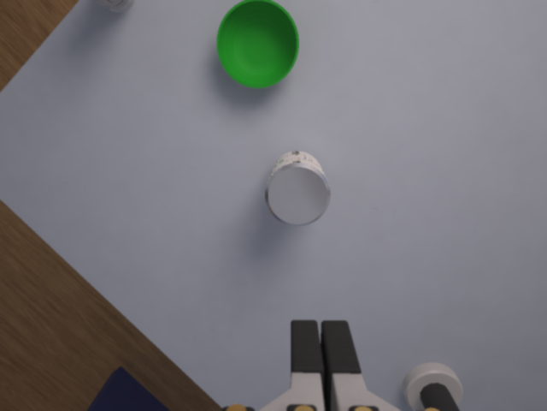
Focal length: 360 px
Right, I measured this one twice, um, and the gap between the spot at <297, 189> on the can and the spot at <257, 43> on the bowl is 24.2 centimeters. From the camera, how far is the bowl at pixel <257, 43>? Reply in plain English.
The camera is 53.9 centimeters from the bowl at pixel <257, 43>.
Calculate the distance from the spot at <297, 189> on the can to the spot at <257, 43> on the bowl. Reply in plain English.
24.2 centimeters
